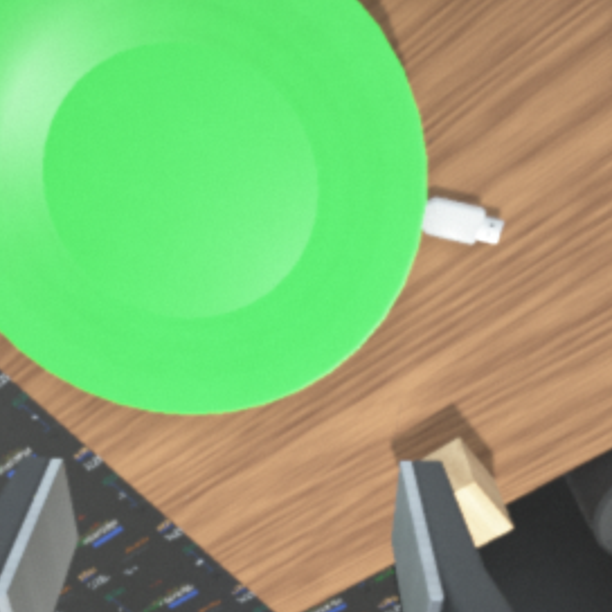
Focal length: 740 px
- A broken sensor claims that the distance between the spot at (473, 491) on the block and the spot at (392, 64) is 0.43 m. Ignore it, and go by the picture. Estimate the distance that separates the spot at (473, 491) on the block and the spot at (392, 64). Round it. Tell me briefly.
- Roughly 0.24 m in a straight line.
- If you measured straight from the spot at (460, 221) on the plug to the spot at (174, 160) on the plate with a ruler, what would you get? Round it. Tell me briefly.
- My estimate is 0.15 m.
